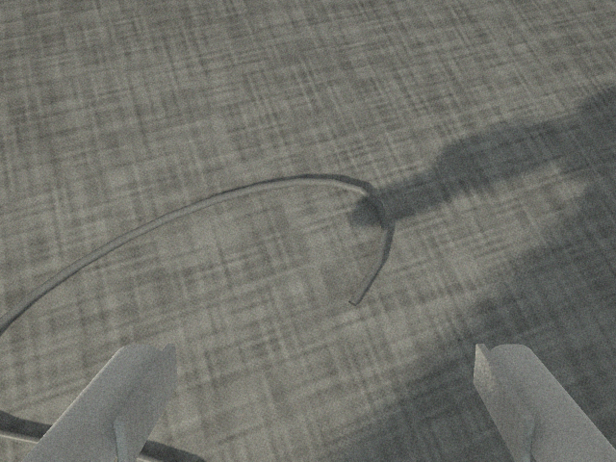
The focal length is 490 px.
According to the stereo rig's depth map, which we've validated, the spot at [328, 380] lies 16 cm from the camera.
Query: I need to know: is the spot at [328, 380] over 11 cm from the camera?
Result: yes
